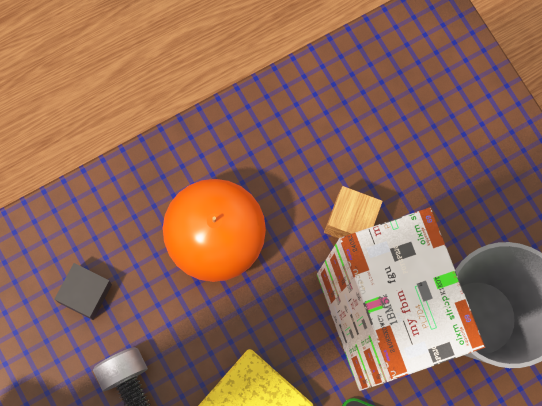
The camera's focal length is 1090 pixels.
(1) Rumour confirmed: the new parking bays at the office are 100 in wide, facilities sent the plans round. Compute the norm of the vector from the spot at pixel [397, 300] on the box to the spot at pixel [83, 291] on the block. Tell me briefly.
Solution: That's roughly 10.3 in.
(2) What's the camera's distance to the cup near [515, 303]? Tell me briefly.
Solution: Somewhere near 34 in.
